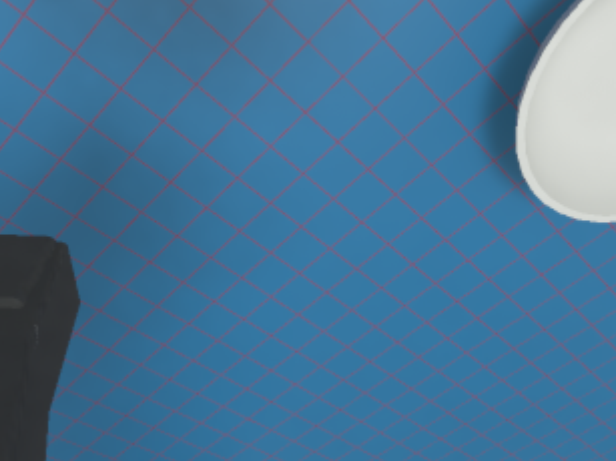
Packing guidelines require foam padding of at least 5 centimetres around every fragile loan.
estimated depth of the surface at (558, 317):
31 centimetres
